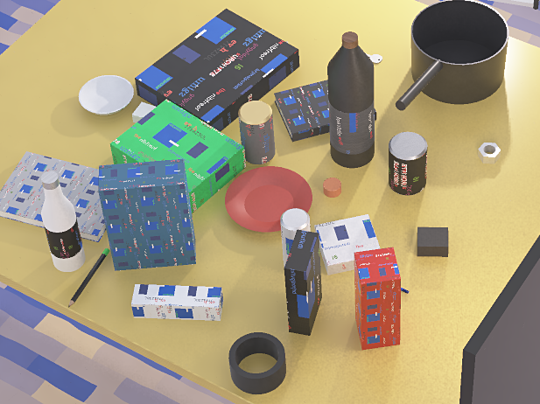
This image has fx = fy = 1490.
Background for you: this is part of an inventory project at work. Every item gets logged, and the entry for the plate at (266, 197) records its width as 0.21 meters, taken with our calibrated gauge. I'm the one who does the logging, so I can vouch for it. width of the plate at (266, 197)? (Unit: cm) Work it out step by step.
Physical size ≈ 21.0 cm (your figure)
No estimate is needed, so the answer is 21.0 cm.
